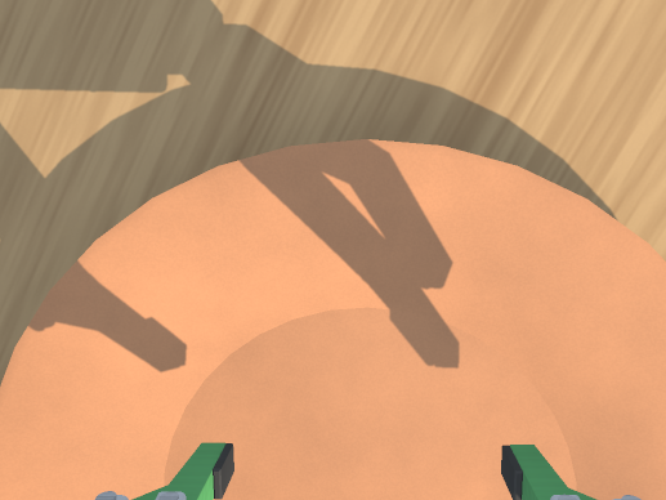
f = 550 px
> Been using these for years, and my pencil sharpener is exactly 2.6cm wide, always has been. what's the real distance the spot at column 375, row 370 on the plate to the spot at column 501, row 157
8.1cm
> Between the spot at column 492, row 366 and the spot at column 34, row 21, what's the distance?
18.6cm
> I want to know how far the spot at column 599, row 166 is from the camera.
17.1cm
